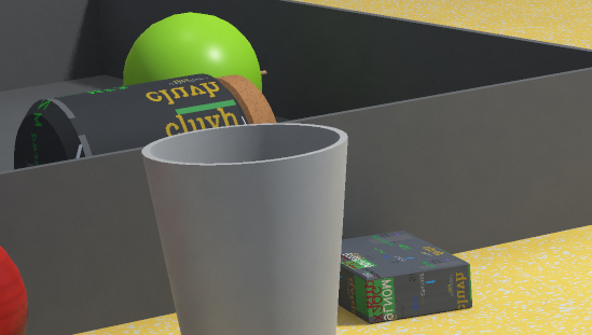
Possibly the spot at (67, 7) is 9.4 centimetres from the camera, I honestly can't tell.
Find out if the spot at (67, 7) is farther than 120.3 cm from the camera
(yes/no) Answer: yes
